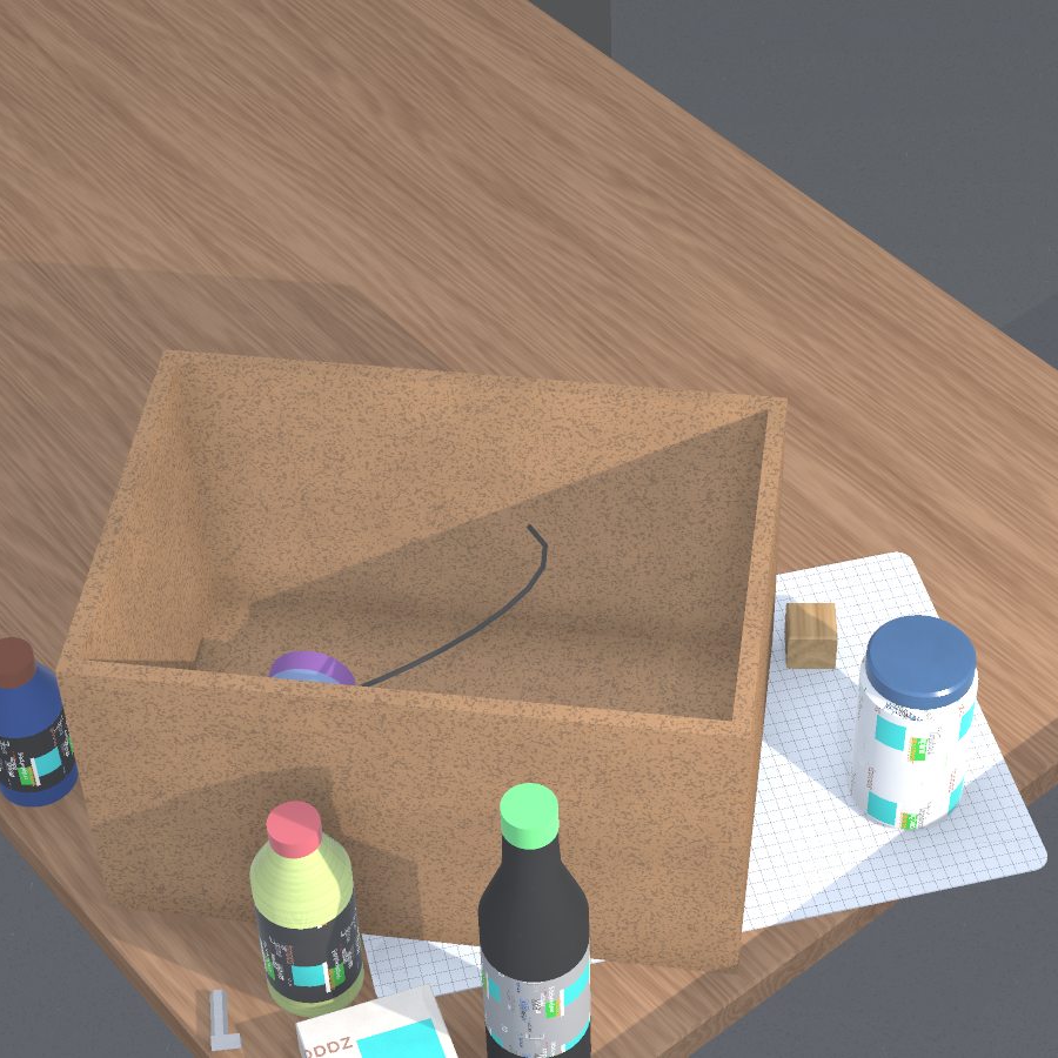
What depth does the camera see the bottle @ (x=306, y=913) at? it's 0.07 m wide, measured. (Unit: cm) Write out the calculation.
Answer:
Real size = 7.0 cm (from the question)
Opposite edges: (257, 915), (355, 902)
Apparent size = √((355 − 257)² + (915 − 902)²) = 99 px
Focal length ≈ 2730 px
Distance from the camera = focal length × real size / apparent size = 2730 × 7.0 / 99 = 193.0 cm
